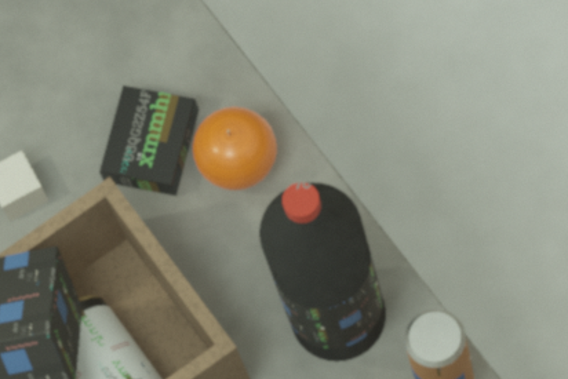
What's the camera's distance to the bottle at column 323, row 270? 2.69 metres
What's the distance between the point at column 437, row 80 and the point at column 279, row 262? 1.03 metres
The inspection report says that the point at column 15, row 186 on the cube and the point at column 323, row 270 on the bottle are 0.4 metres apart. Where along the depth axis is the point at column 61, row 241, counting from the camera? 2.9 metres
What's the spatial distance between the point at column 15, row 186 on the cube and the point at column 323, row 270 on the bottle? 0.4 metres
